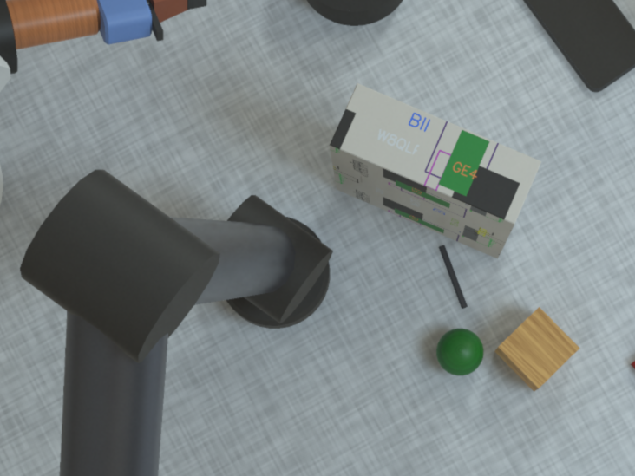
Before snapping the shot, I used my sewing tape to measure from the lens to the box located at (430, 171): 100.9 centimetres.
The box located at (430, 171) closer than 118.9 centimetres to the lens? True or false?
True
